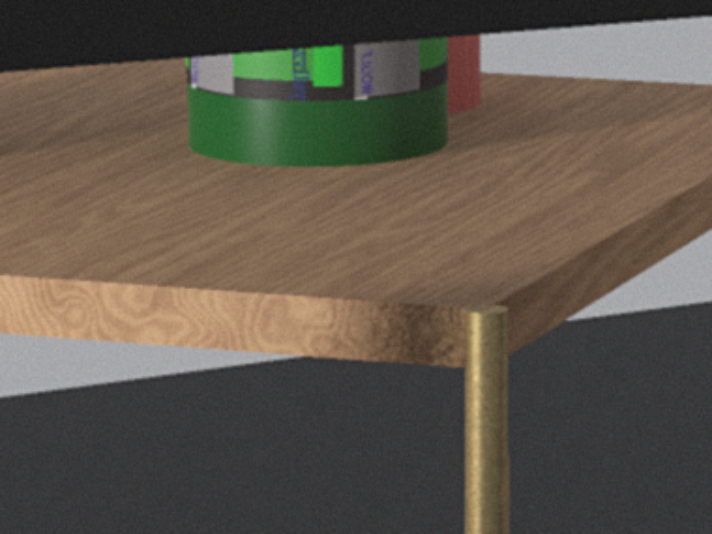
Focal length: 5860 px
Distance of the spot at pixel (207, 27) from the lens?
Approximately 0.908 m.

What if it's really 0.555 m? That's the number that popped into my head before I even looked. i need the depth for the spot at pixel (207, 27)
The depth is 0.908 m.

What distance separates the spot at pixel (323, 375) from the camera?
Its depth is about 6.252 m.

